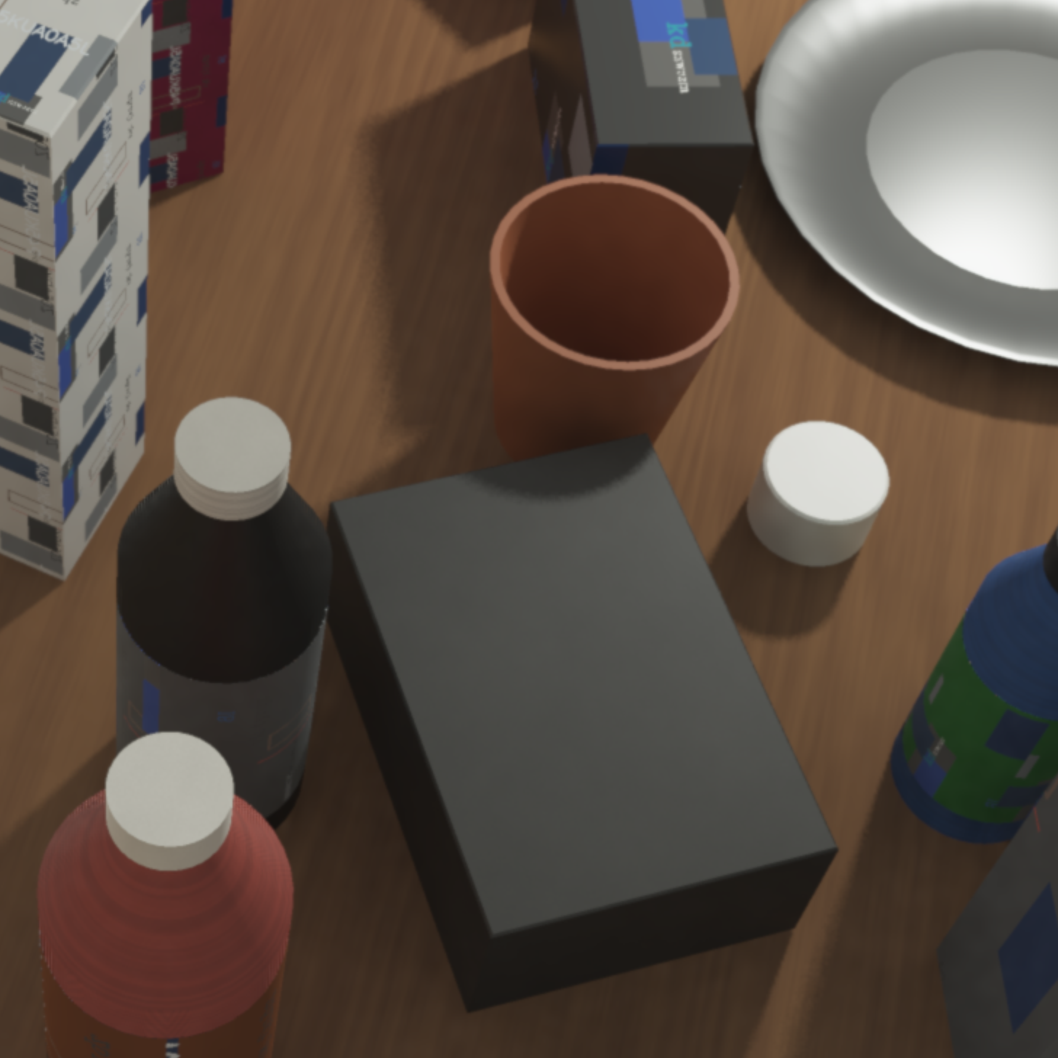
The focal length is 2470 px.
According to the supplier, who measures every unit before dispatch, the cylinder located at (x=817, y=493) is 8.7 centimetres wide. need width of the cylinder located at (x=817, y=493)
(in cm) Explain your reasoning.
Real span = 8.7 cm (as stated)
Answer: 8.7 cm
